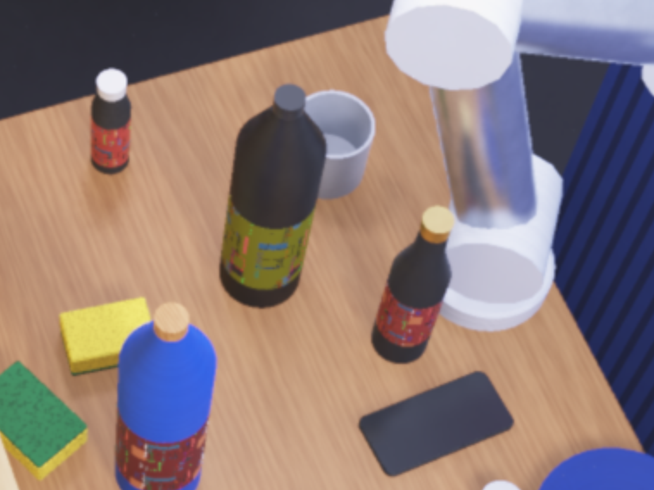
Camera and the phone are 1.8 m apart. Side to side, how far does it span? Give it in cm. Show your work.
Distance = 180.0 cm (your figure)
Edges: (423, 391), (448, 454)
Apparent size = √((448 - 423)² + (454 - 391)²) = 68 px
Focal length ≈ 1750 px
Real size = distance · apparent size / focal length = 180.0 · 68 / 1750 = 7.0 cm
